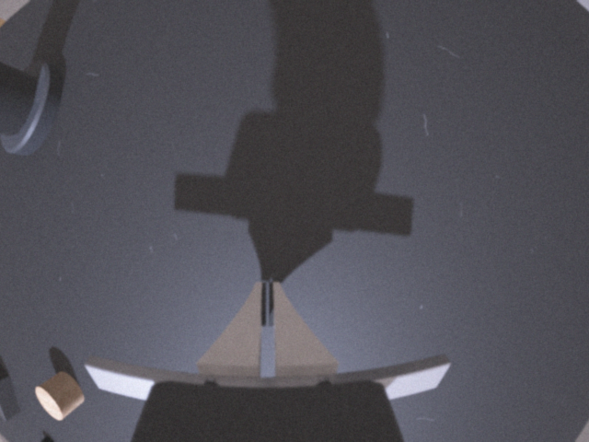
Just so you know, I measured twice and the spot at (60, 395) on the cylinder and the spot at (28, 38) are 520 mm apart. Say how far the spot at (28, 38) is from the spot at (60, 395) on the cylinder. 520 mm
